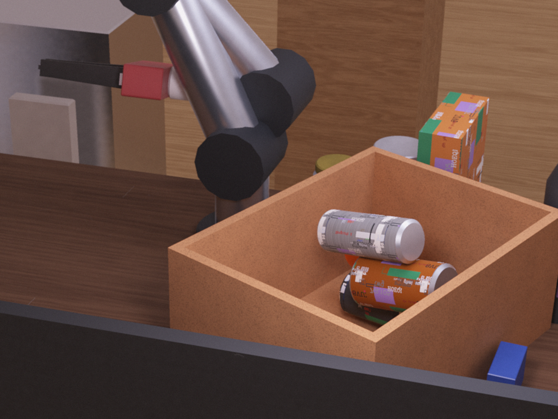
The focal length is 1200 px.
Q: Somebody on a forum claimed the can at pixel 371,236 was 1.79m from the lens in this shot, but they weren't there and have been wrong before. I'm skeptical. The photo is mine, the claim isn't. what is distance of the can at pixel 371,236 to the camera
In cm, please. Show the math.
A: Actual size ≈ 5.2 cm
Endpoints: (367, 257), (373, 214)
Apparent size = √((373 − 367)² + (257 − 214)²) = 43 px
Distance from the camera = focal length × actual size ÷ apparent size = 1200 × 5.2 ÷ 43 = 145.1 cm
